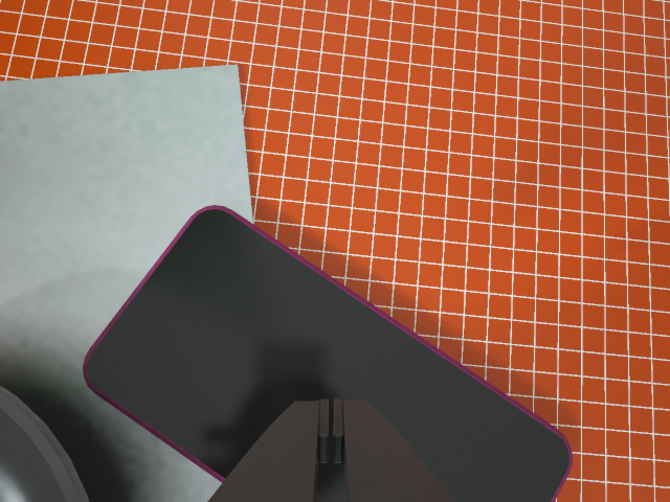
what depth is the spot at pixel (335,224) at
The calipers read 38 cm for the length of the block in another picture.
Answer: 20.9 cm.
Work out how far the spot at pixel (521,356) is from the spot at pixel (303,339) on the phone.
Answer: 8.2 cm.
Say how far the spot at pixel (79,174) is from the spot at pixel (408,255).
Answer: 12.6 cm.
